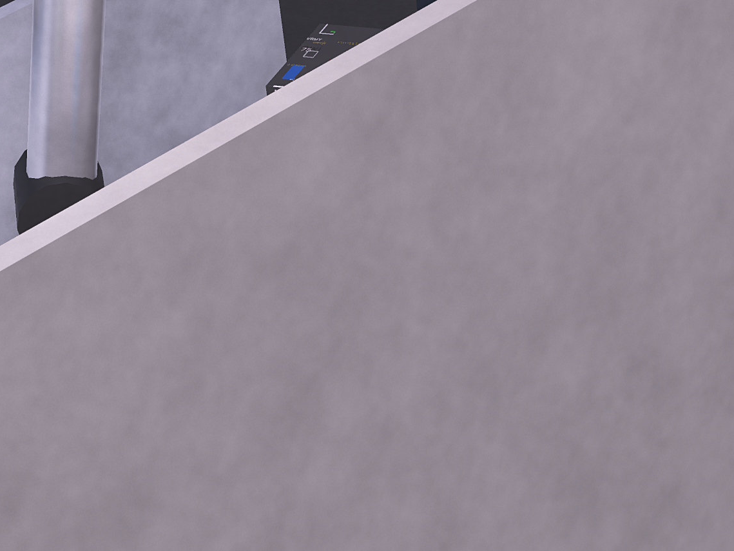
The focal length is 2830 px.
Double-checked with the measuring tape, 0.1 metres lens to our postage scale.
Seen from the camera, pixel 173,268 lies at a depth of 1.53 metres.
